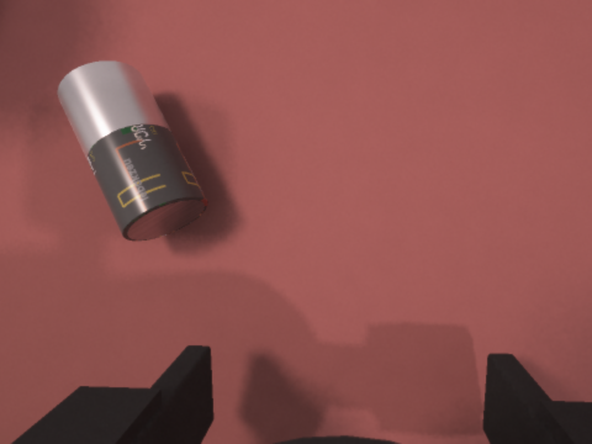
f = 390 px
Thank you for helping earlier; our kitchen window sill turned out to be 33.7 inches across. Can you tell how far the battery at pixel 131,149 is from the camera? The battery at pixel 131,149 has a depth from the camera of 4.5 inches.
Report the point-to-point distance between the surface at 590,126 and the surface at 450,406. In the real scene, the surface at 590,126 and the surface at 450,406 are separated by 3.7 inches, point to point.
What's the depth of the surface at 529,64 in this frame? Seen from the camera, the surface at 529,64 lies at a depth of 4.6 inches.
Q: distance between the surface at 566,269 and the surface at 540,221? In the real scene, the surface at 566,269 and the surface at 540,221 are separated by 0.6 inches, point to point.
